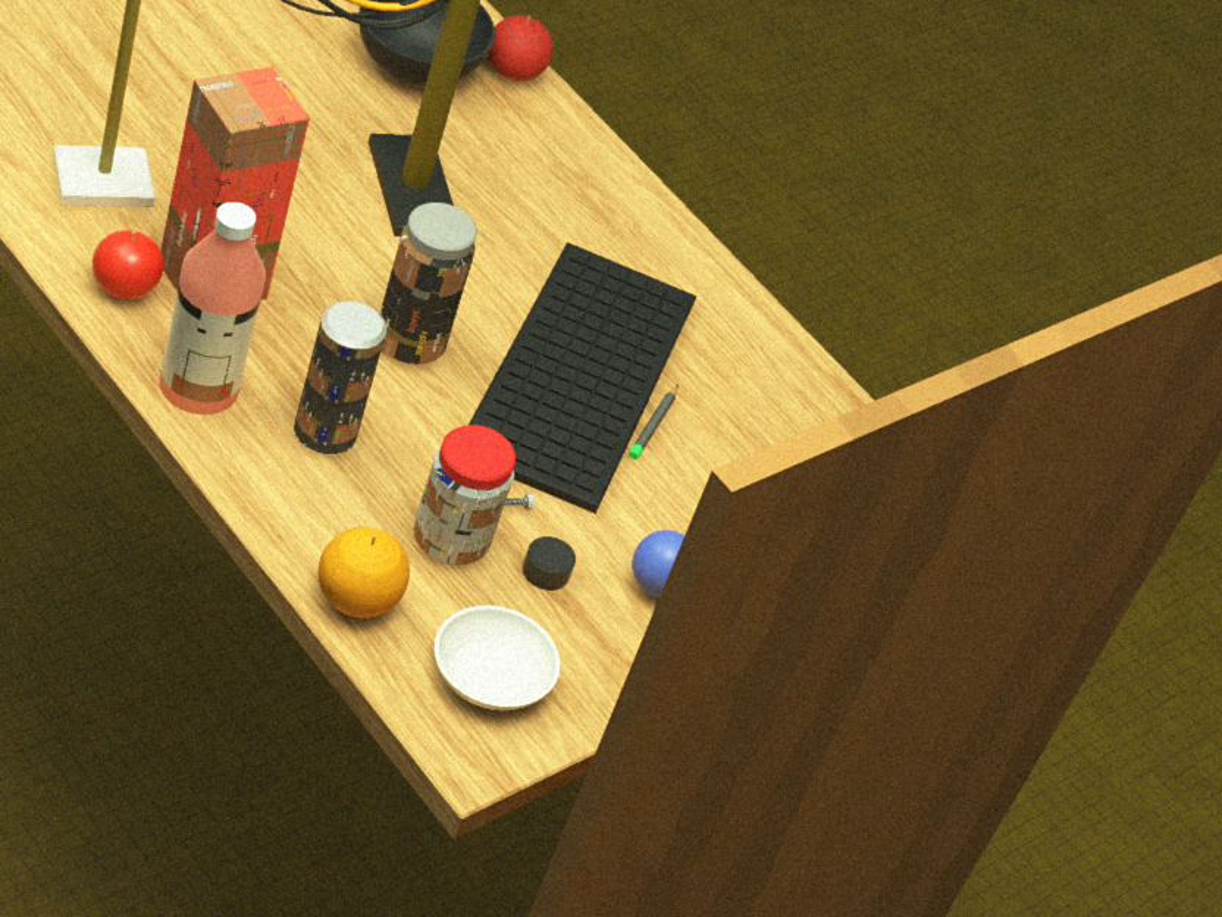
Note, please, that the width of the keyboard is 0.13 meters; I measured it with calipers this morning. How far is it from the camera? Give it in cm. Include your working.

Physical span ≈ 13.0 cm, as given
Edge pixels: (511, 344), (645, 406)
Span in pixels = √((645 - 511)² + (406 - 344)²) = 148 px
Focal length ≈ 2740 px
Distance from the camera = focal length × physical span / span in pixels = 2740 × 13.0 / 148 = 240.7 cm
